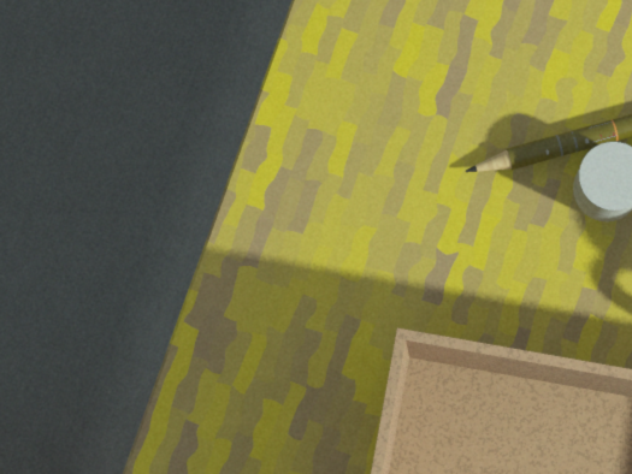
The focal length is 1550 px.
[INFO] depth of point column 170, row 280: 172 cm
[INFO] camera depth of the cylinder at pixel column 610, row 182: 89 cm
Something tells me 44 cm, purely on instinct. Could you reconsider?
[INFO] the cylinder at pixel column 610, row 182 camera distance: 89 cm
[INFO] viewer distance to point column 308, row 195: 94 cm
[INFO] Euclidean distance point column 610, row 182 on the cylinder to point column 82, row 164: 96 cm
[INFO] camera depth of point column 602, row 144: 89 cm
